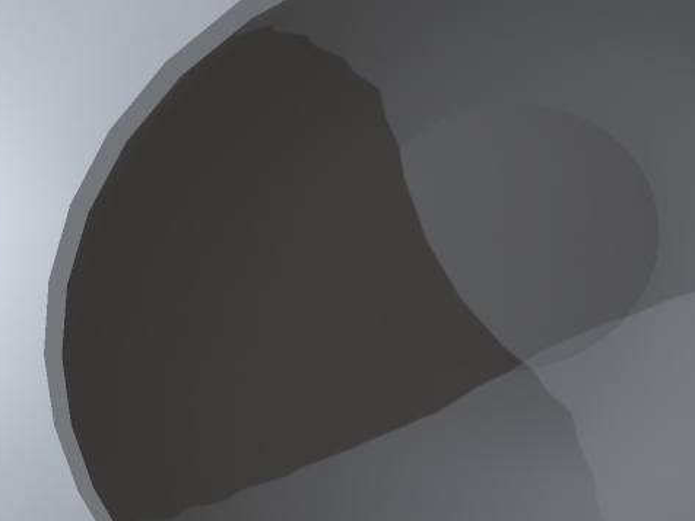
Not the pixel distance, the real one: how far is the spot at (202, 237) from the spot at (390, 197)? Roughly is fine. Somewhere around 4 centimeters.
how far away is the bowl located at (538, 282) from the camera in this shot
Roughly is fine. 25 centimeters or so.
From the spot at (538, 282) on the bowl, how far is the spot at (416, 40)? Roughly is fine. That's roughly 7 centimeters.
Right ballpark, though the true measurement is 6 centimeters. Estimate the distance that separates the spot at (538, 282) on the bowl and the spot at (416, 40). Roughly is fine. I get 6 centimeters.
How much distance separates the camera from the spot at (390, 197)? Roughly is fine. That's 22 centimeters.
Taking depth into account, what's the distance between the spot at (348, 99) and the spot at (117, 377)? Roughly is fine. 7 centimeters
